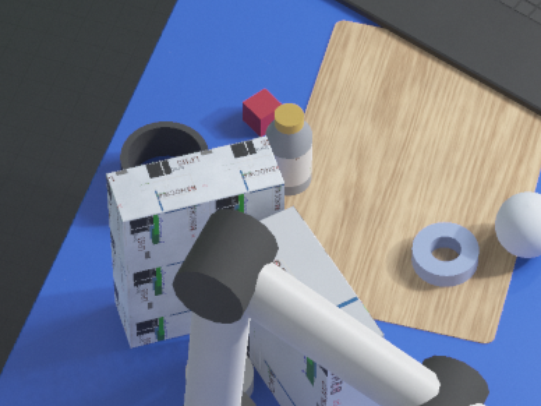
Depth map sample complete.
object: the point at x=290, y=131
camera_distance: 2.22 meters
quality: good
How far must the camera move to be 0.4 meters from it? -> 1.82 meters
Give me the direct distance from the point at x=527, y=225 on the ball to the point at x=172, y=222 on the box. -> around 0.29 meters
